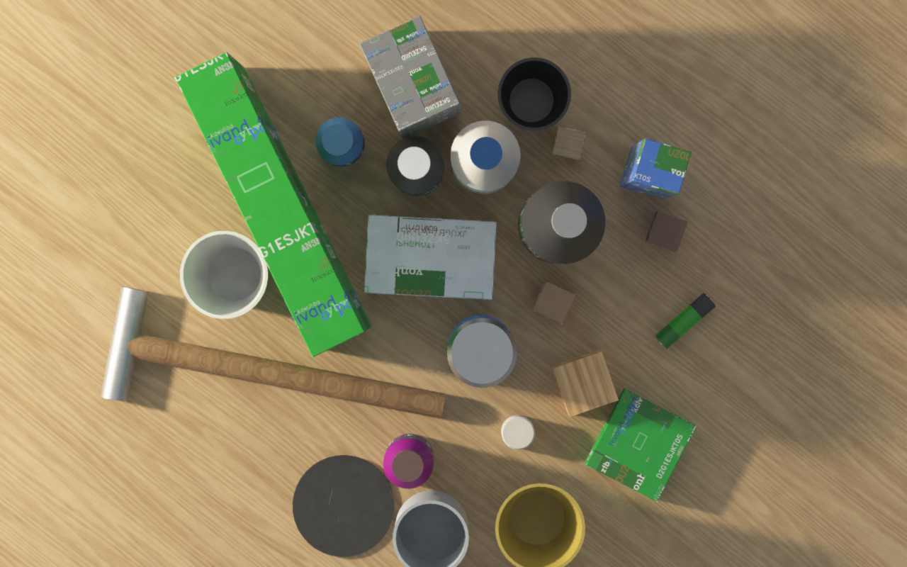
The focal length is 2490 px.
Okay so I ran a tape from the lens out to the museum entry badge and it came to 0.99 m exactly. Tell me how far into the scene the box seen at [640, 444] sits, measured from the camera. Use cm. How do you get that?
Actual size ≈ 8.0 cm
Endpoints: (603, 426), (676, 463)
Size in pixels = √((676 − 603)² + (463 − 426)²) = 82 px
Depth = focal length × actual size ÷ size in pixels = 2490 × 8.0 ÷ 82 = 242.9 cm
